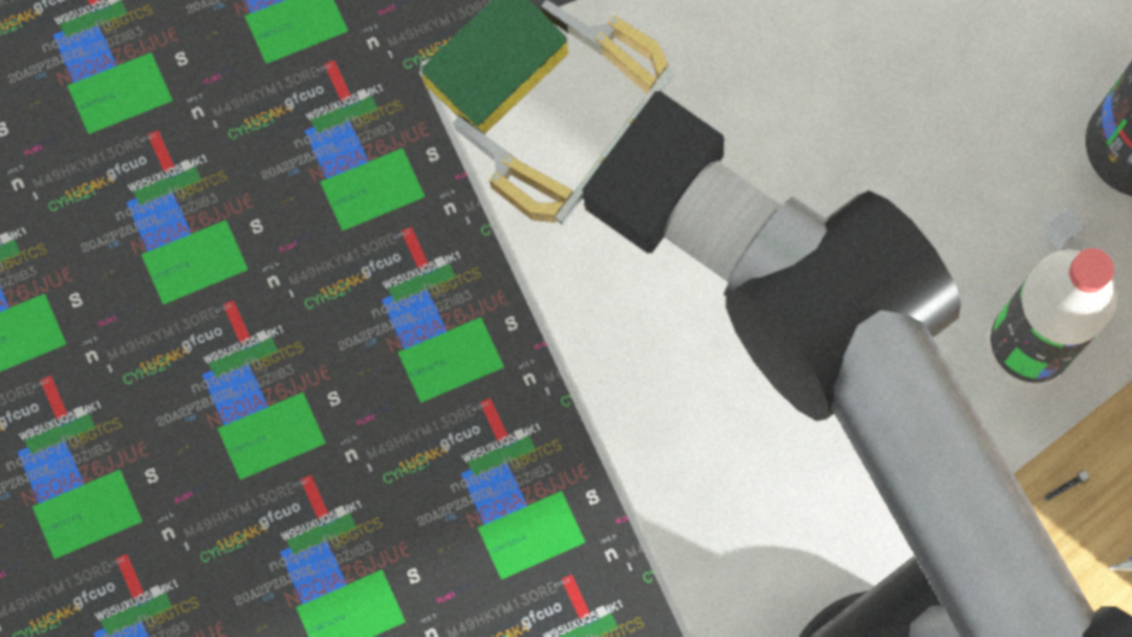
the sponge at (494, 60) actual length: 0.09 meters
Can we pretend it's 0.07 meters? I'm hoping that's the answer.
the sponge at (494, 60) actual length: 0.09 meters
